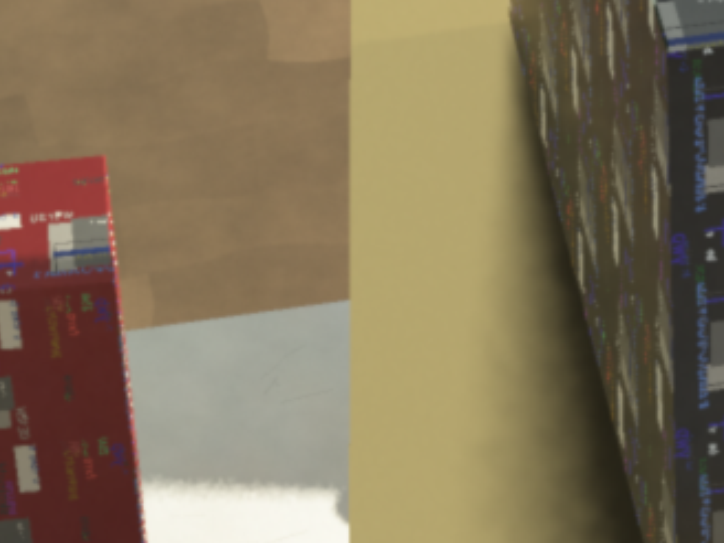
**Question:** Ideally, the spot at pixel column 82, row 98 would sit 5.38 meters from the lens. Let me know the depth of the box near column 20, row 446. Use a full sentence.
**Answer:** Along the camera's viewing axis, the box near column 20, row 446 is 1.85 meters out.

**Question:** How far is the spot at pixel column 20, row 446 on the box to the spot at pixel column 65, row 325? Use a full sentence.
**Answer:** The vector from the spot at pixel column 20, row 446 on the box to the spot at pixel column 65, row 325 has a length of 0.06 meters.

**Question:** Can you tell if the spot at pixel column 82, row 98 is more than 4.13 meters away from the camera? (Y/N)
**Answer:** N

